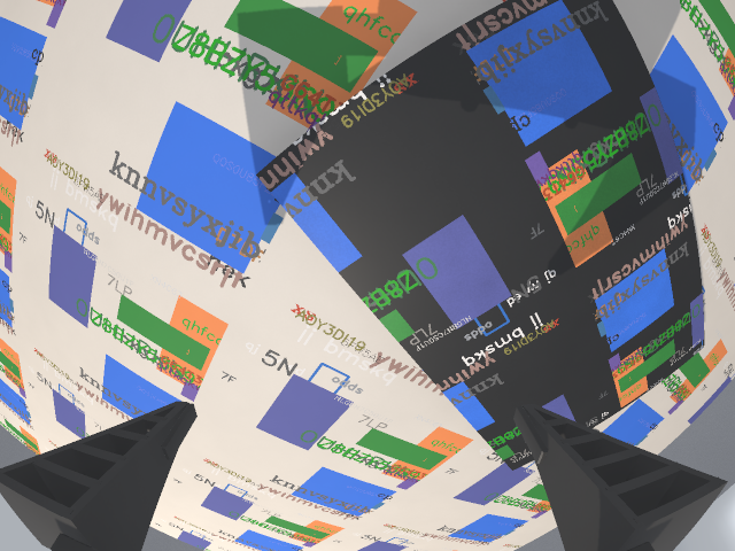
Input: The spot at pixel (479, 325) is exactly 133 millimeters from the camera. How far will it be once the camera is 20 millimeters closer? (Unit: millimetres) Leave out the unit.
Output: 113
